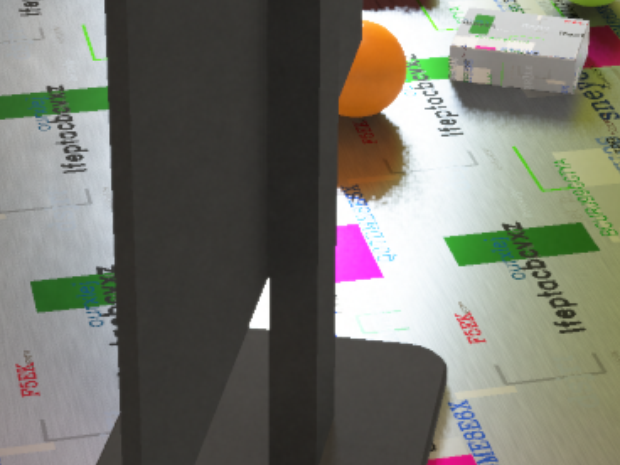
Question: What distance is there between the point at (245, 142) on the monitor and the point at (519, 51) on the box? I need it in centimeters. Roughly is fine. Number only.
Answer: 59

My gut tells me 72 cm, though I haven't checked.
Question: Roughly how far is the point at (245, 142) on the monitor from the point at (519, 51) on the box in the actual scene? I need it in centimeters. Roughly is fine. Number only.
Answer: 59

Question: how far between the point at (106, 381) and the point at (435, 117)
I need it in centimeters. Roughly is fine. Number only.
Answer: 39

